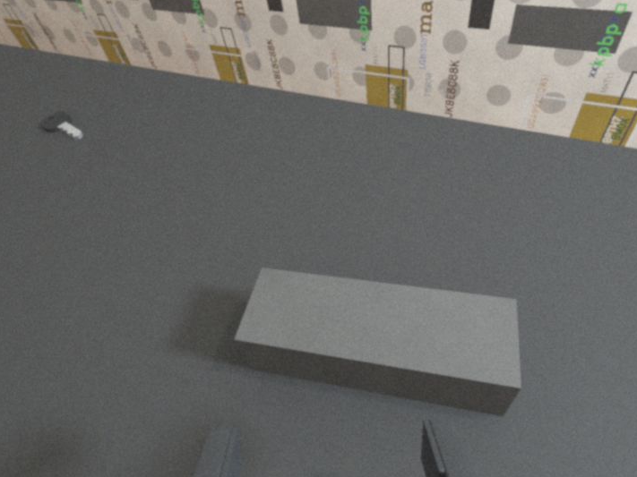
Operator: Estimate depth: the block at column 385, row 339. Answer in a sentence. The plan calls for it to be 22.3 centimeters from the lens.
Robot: Seen from the camera, the block at column 385, row 339 lies at a depth of 14.7 centimeters.
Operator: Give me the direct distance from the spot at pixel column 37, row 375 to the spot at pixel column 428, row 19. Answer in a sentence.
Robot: Going straight from the spot at pixel column 37, row 375 to the spot at pixel column 428, row 19 covers 45.5 centimeters.
